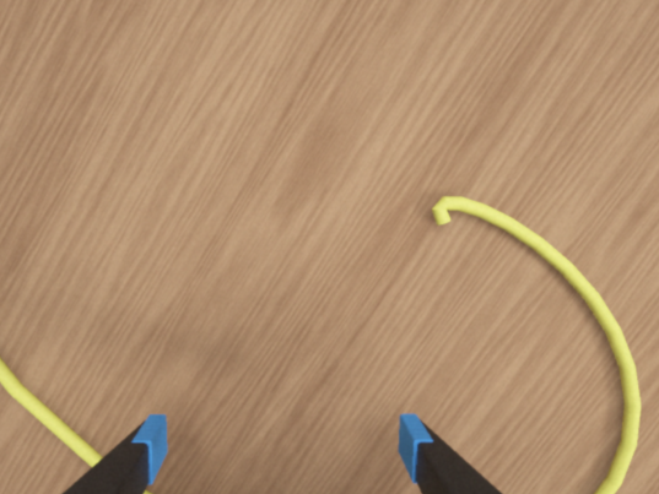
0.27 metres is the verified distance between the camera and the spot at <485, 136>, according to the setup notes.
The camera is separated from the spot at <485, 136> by 0.27 metres.
